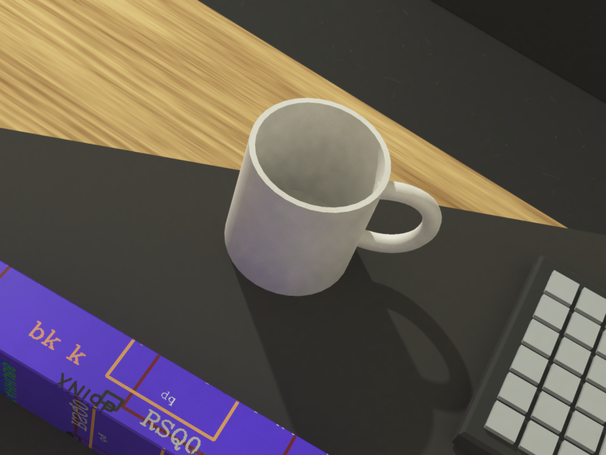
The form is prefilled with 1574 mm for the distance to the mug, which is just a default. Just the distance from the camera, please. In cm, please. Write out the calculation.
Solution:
Physical size ~ 9.8 cm
Opposite edges: (224, 230), (389, 157)
Size in pixels = sqrt((389 - 224)**2 + (230 - 157)**2) = 180 px
Focal length ~ 940 px
Depth = focal length * physical size / size in pixels = 940 * 9.8 / 180 = 51.2 cm
